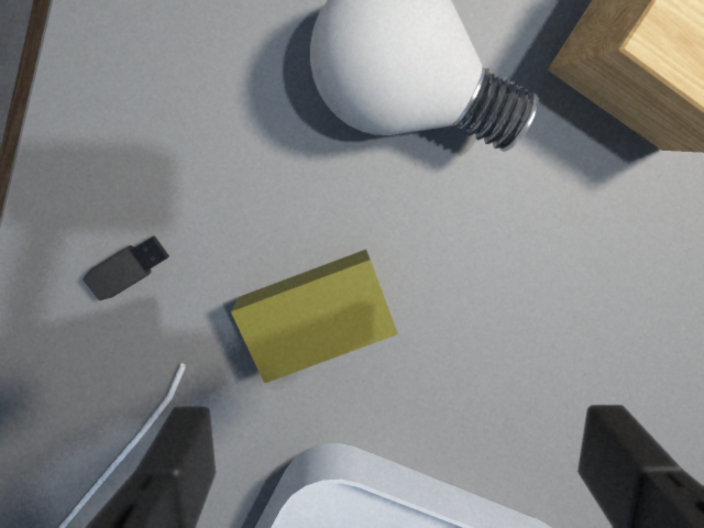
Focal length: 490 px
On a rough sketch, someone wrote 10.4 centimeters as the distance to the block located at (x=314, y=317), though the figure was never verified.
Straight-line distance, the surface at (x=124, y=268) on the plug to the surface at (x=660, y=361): 27.8 centimeters.
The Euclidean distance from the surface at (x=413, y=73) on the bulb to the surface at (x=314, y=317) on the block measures 11.3 centimeters.
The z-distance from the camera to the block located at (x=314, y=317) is 22.5 centimeters.
